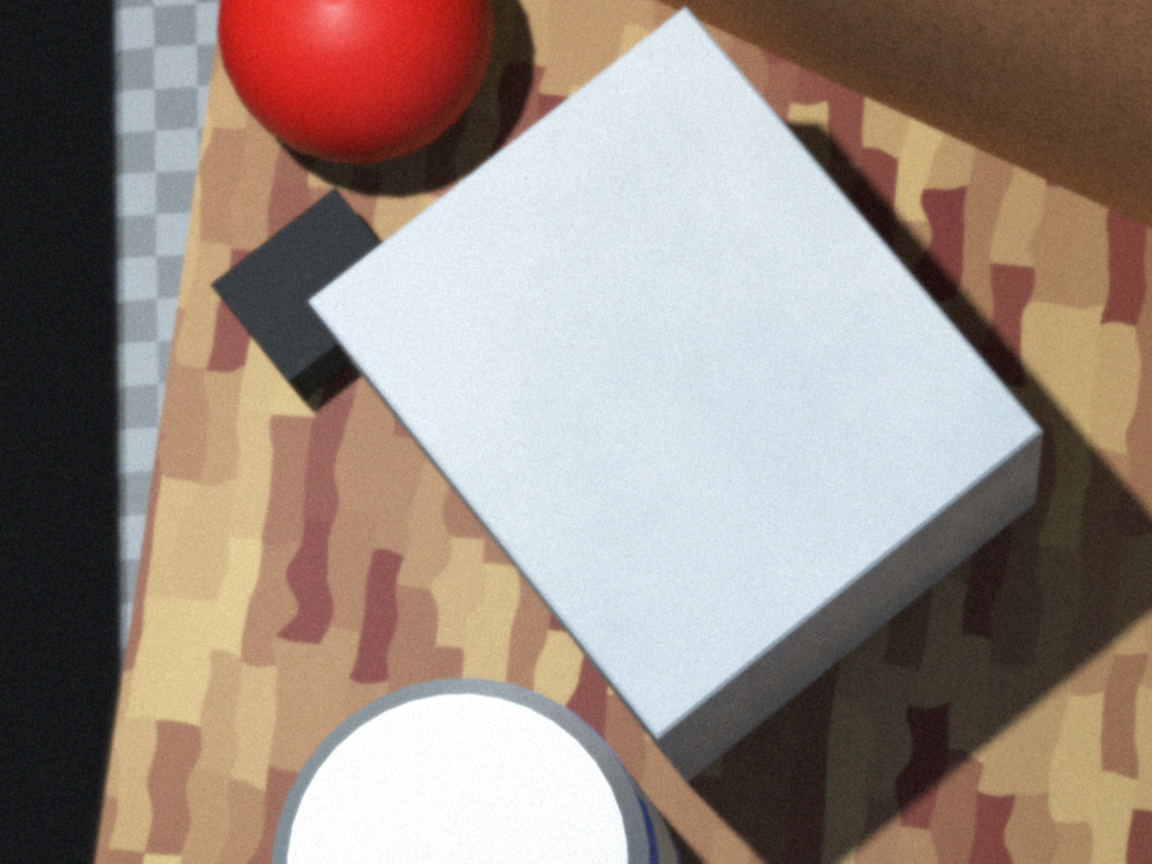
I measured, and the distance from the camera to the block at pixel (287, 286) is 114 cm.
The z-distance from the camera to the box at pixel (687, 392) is 104 cm.
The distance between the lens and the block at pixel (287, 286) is 114 cm.
